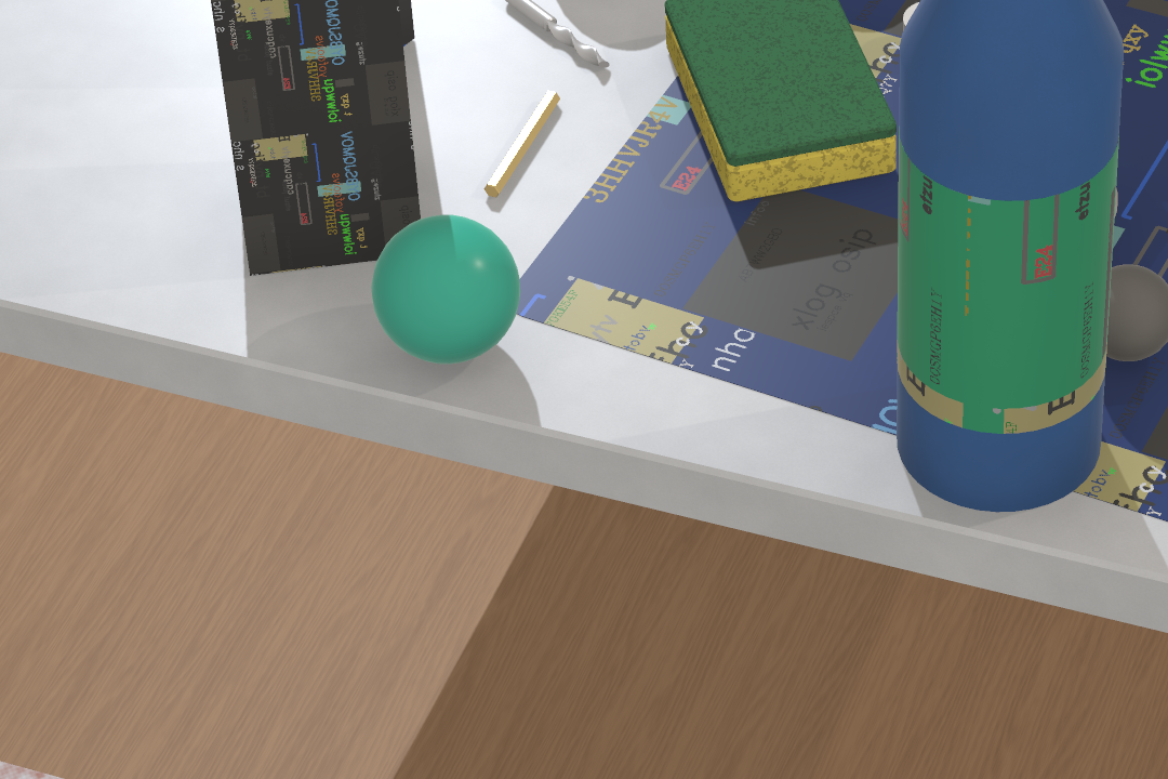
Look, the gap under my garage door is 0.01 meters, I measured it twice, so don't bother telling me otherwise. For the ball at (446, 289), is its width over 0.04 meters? Yep.
